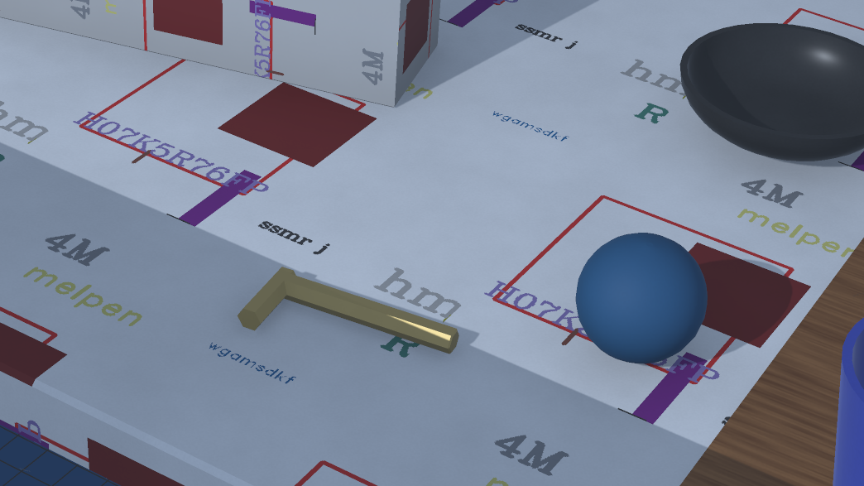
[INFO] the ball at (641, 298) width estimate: 4.4 centimetres
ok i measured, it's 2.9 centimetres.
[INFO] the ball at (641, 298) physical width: 2.9 centimetres
